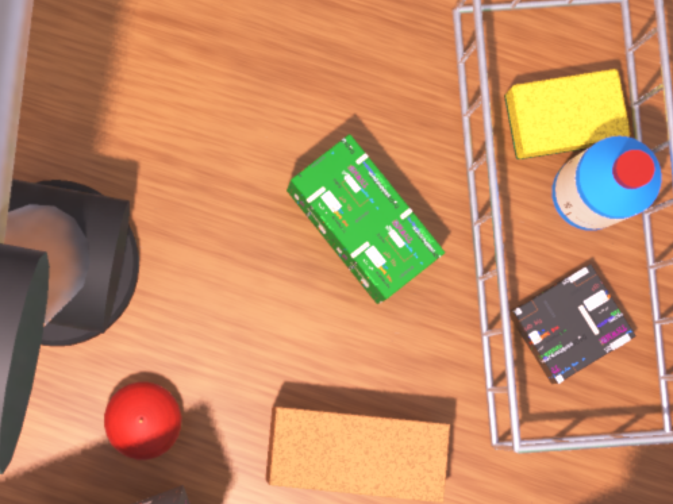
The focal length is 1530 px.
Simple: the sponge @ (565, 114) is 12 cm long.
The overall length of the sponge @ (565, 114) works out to 12 cm.
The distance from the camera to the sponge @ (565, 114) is 161 cm.
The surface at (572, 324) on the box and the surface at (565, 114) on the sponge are 22 cm apart.
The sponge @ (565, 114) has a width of 8 cm.
